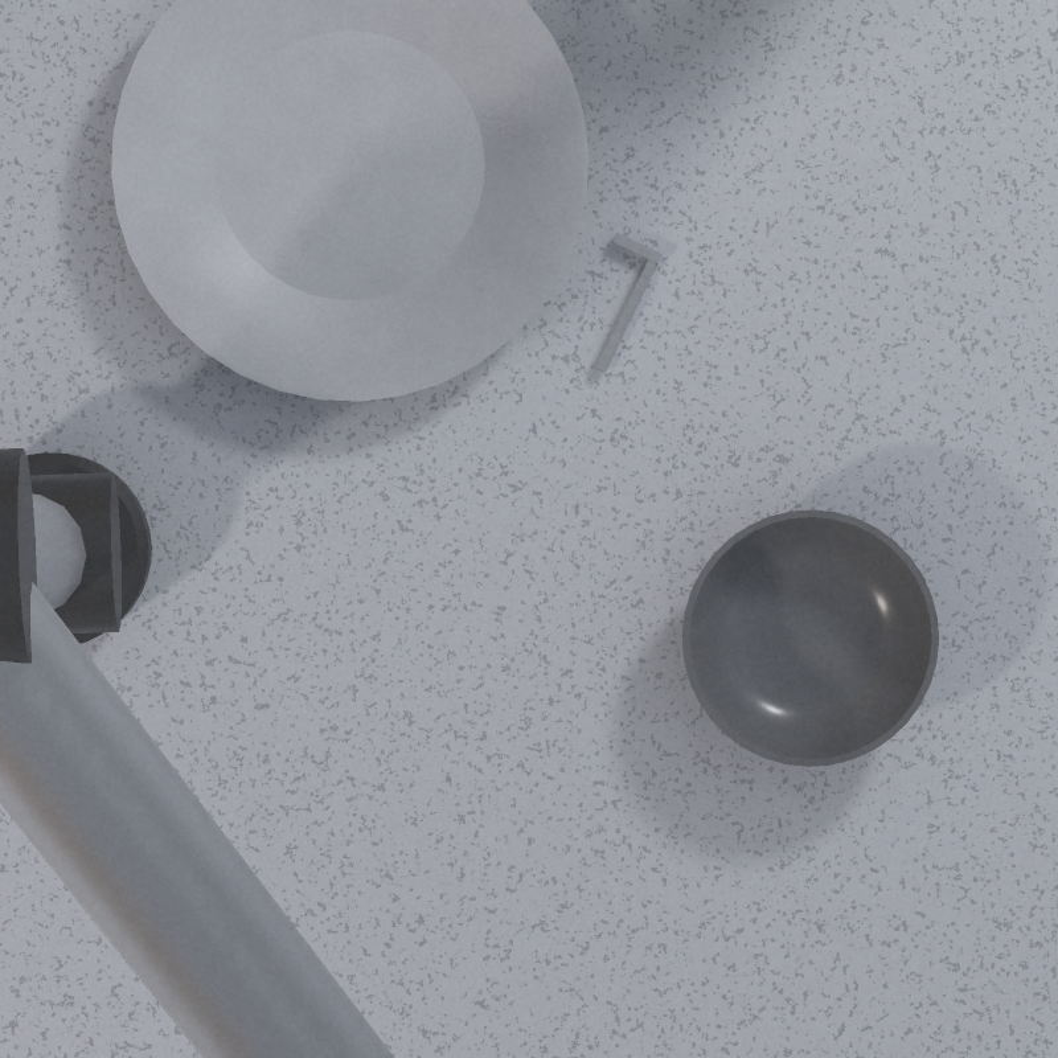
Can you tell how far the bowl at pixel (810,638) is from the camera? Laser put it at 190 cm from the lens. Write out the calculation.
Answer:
Depth = 190.0 cm (your figure)
No estimate is needed, so the answer is 190.0 cm.
